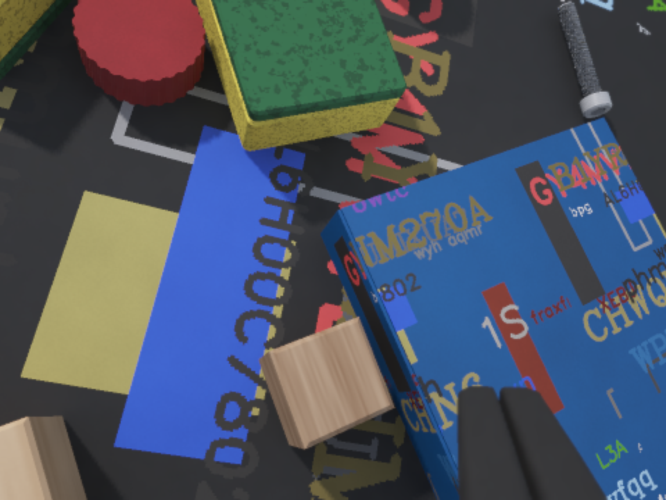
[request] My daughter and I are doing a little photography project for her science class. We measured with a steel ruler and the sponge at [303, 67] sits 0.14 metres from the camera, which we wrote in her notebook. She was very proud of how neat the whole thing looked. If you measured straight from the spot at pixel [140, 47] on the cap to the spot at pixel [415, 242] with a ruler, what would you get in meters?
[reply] 0.083 m
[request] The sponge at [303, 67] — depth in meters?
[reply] The stated value is 0.14 m.
